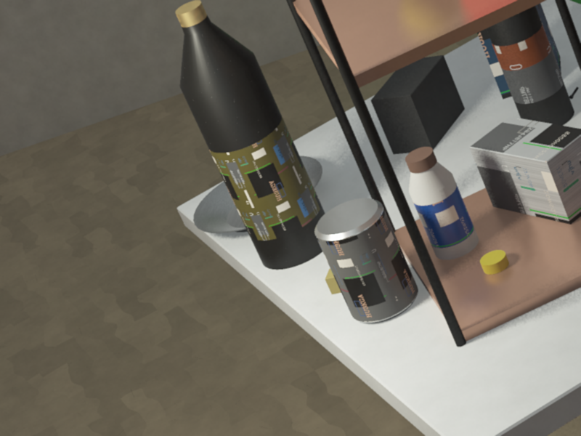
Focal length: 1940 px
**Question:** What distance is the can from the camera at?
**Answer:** 6.3 ft

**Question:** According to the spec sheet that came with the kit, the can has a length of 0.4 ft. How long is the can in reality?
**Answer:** 0.4 ft

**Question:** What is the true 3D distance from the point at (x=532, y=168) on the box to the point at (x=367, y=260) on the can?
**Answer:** 0.6 ft

